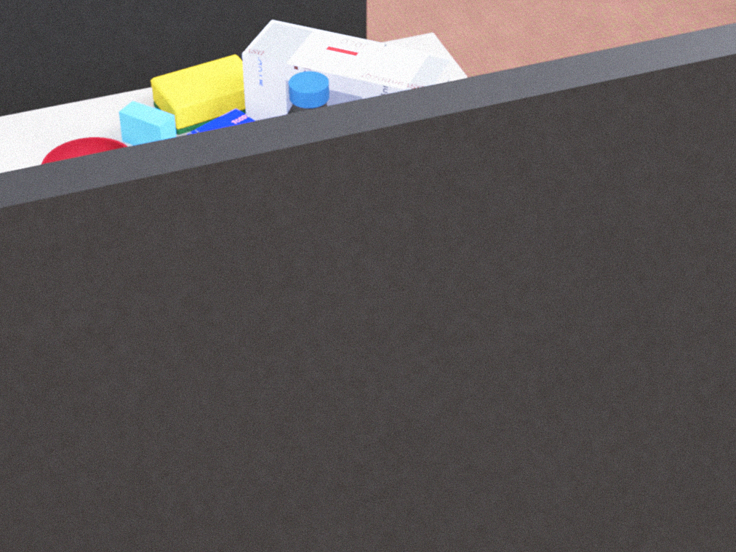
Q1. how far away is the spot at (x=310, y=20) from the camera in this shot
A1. 172.5 centimeters

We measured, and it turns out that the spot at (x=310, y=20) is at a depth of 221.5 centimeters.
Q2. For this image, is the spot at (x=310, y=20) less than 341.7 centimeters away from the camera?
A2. Yes

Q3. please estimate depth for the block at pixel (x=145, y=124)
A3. 170.9 centimeters

